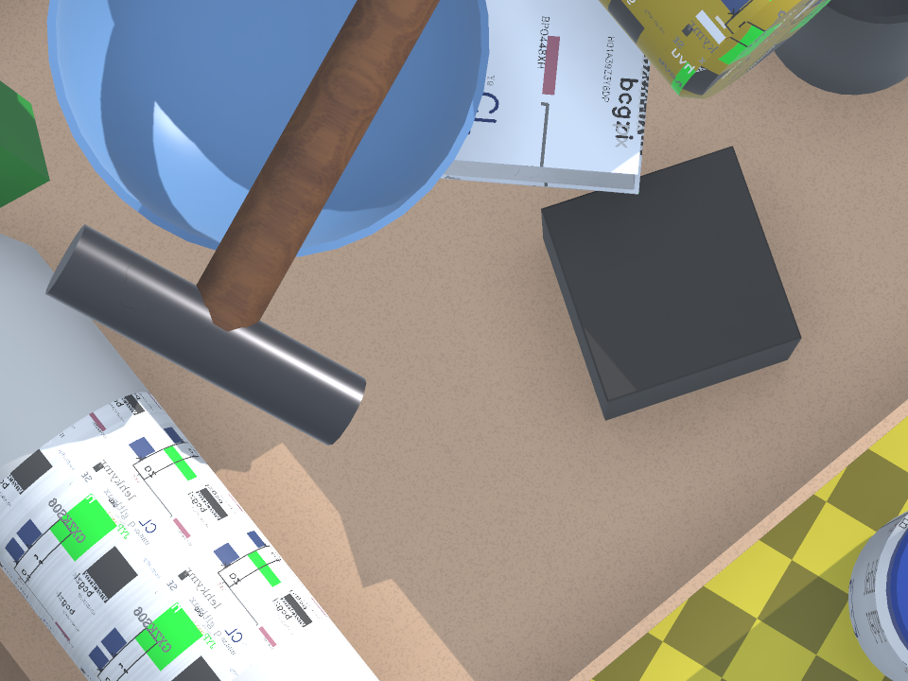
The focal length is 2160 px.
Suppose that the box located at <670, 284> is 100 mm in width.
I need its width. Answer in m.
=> 0.1 m
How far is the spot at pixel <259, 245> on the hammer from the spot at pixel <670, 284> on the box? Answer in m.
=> Straight line: 0.232 m.
